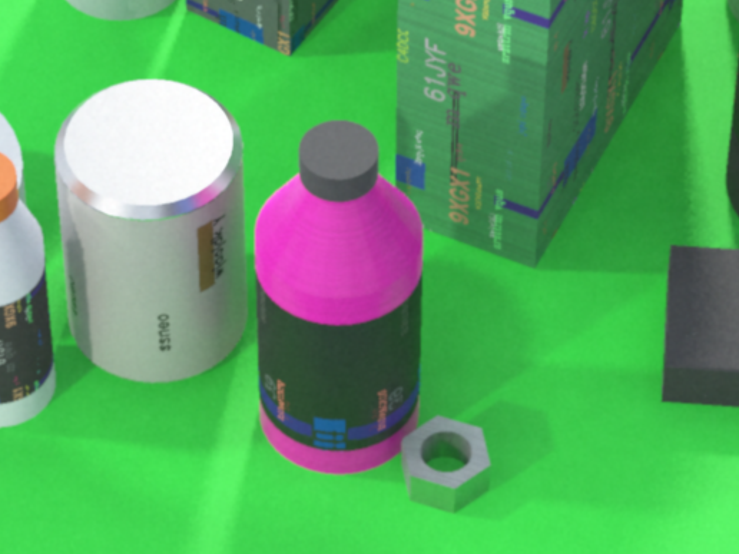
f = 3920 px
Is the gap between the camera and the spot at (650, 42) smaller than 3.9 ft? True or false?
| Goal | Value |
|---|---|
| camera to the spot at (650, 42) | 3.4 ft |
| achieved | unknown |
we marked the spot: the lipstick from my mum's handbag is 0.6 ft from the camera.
False

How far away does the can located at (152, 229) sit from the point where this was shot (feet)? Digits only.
5

